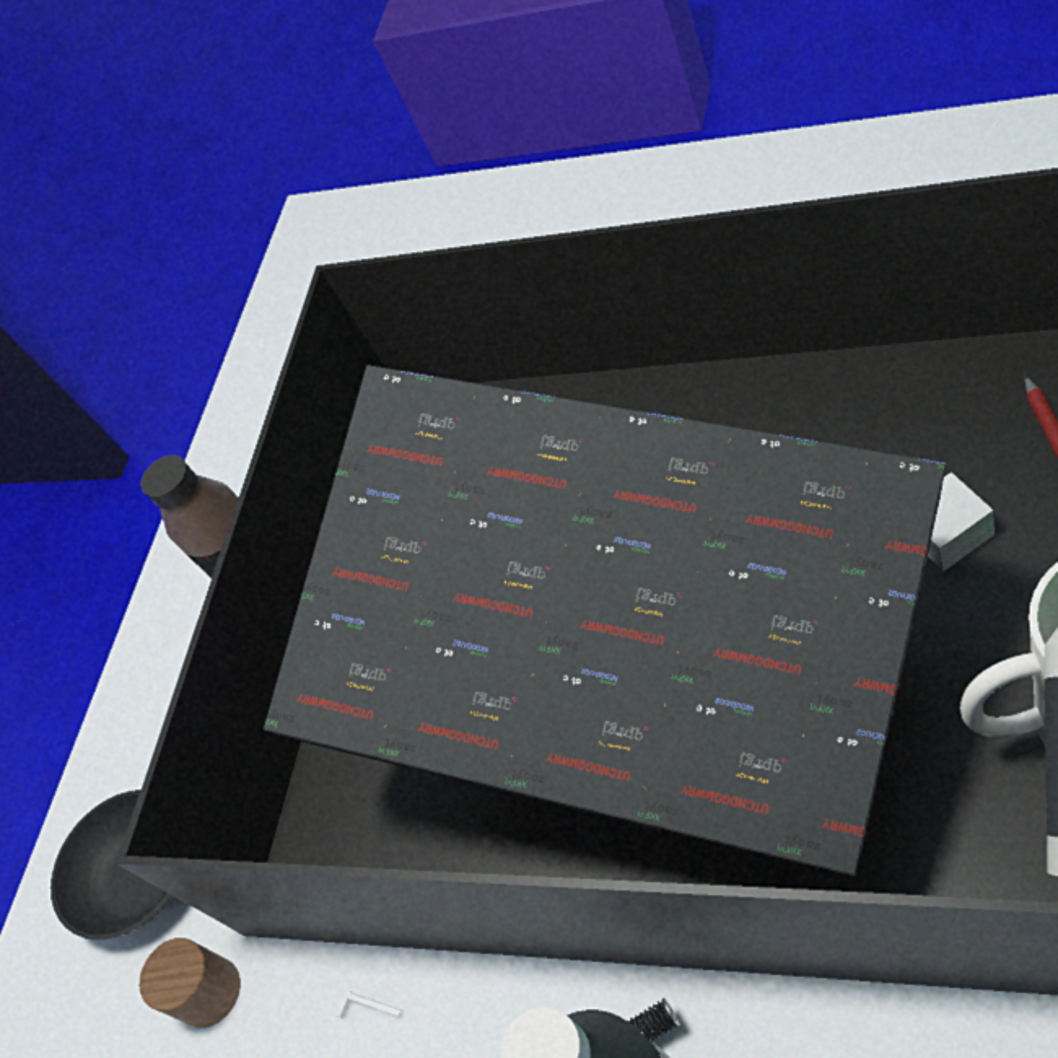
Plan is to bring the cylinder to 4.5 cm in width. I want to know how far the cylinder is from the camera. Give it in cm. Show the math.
True span ≈ 5.3 cm
Opposite edges: (145, 961), (233, 1004)
Span in pixels = √((233 - 145)² + (1004 - 961)²) = 98 px
Focal length ≈ 1300 px
Distance = focal length · true span / span in pixels = 1300 · 5.3 / 98 = 70.3 cm
